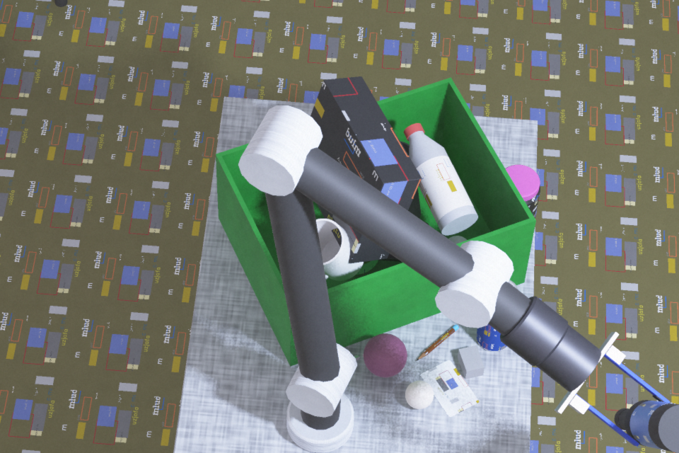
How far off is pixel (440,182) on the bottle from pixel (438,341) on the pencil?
0.25 m

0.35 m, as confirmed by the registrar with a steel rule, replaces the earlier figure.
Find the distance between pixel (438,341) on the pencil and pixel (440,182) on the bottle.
0.35 m

